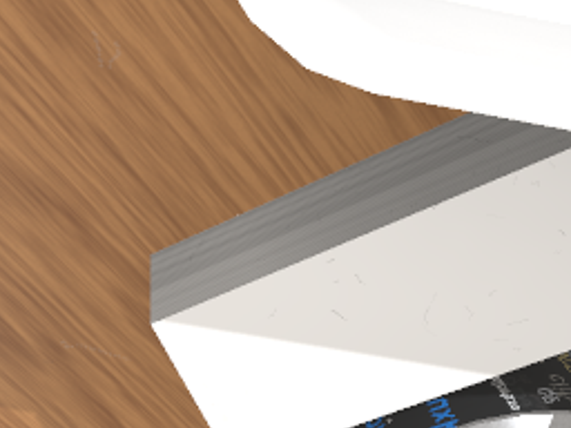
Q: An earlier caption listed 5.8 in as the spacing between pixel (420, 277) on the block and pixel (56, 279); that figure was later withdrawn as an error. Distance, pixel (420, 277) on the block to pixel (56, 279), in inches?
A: The distance is about 2.9 in.
